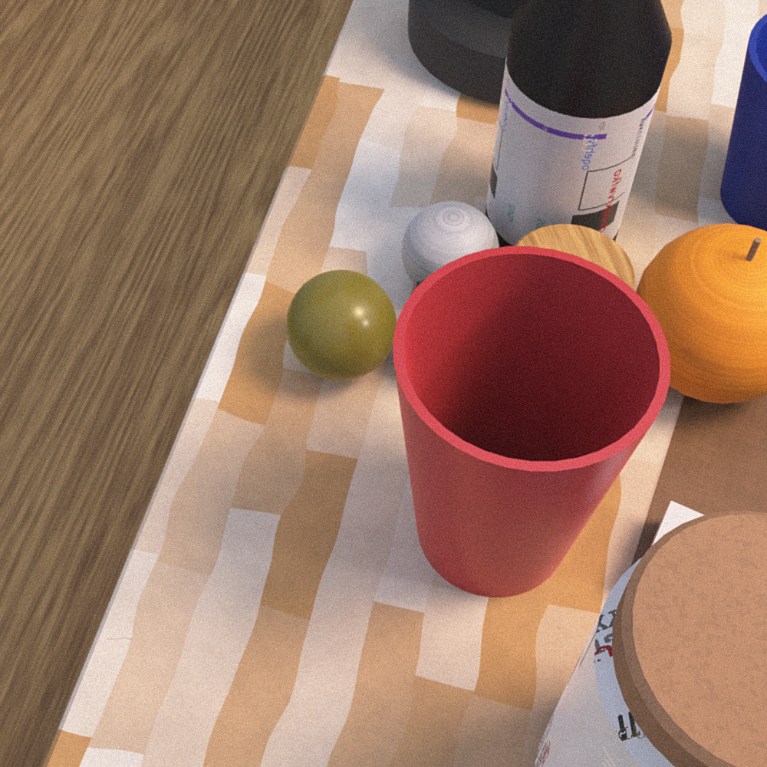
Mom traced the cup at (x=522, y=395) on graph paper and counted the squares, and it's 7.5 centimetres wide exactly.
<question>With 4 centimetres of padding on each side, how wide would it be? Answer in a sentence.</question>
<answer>Going by the figure you gave, it's 15.5 centimetres.</answer>
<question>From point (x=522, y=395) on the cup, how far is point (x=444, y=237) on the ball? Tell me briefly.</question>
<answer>Straight line: 8.3 centimetres.</answer>
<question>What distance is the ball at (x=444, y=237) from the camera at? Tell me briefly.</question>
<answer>42.8 centimetres from the camera.</answer>
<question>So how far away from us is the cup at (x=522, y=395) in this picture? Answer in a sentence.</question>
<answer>The depth is 37.8 centimetres.</answer>
